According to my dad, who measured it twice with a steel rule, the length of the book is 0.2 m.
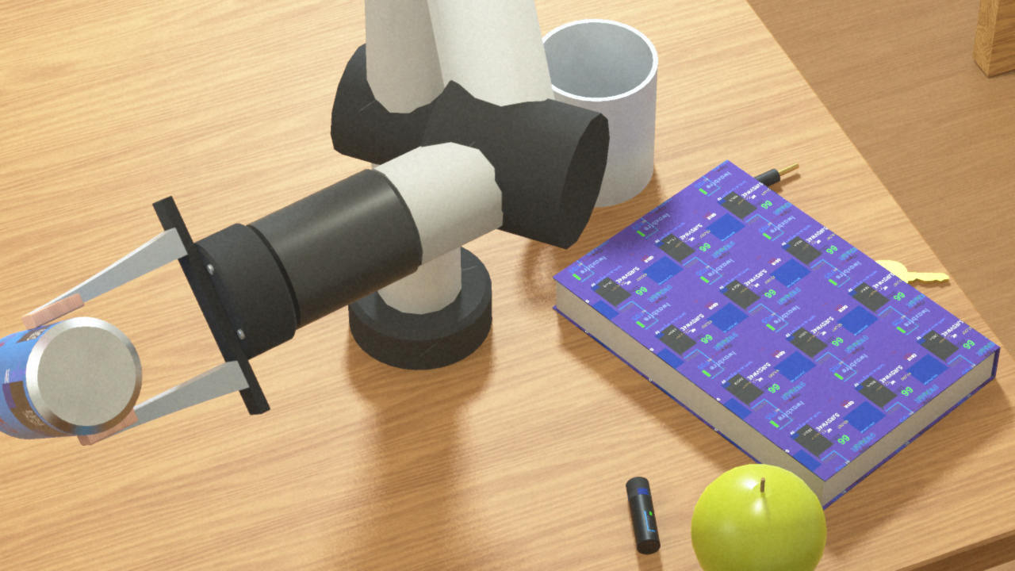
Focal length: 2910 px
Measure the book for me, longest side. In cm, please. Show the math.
Physical size: about 20.0 cm, as given
So the length is 20.0 cm.
